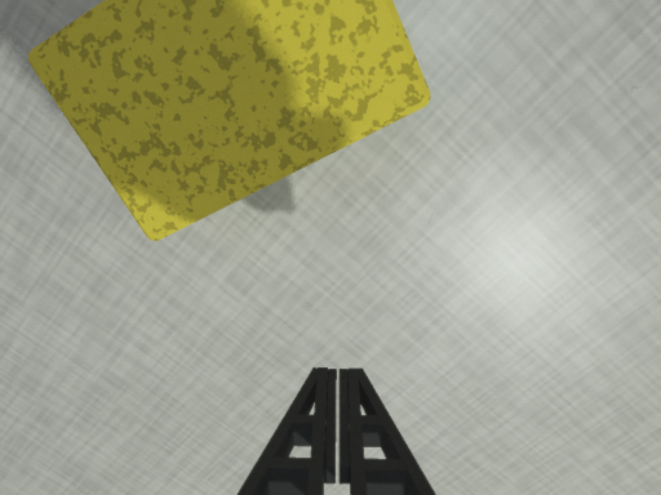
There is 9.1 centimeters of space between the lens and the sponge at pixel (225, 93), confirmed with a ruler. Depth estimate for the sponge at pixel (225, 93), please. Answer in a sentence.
No need to estimate: it's 9.1 centimeters.
